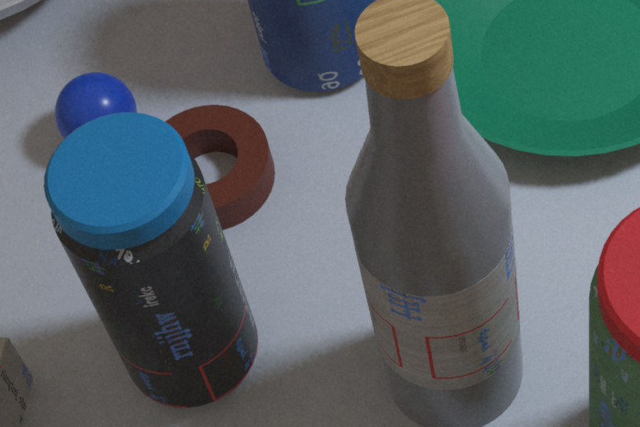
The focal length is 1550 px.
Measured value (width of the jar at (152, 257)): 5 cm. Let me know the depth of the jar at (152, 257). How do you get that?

Real size ≈ 5.0 cm (given)
Opposite edges: (87, 293), (221, 226)
Size in the image = √((221 - 87)² + (293 - 226)²) = 150 px
Distance from the camera = focal length × real size / size in the image = 1550 × 5.0 / 150 = 51.7 cm
